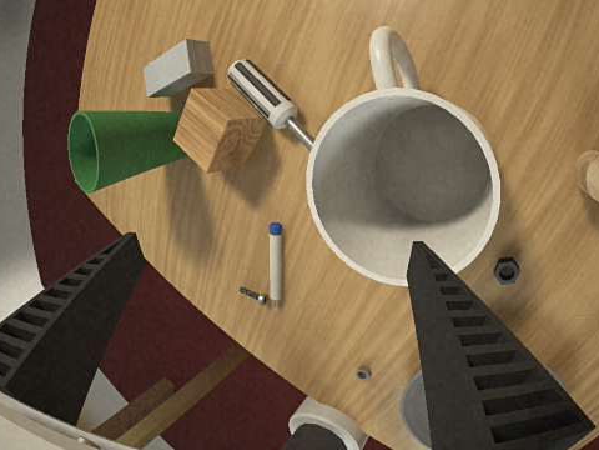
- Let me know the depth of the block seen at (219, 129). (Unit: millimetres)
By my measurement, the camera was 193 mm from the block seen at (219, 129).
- 193 mm
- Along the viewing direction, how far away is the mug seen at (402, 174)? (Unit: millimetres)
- Around 181 mm
